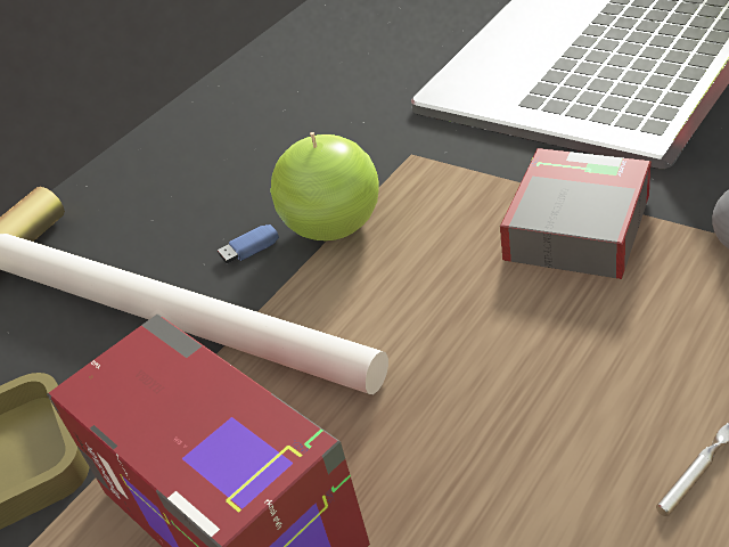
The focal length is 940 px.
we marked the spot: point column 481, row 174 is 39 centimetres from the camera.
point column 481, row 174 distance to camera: 39 centimetres
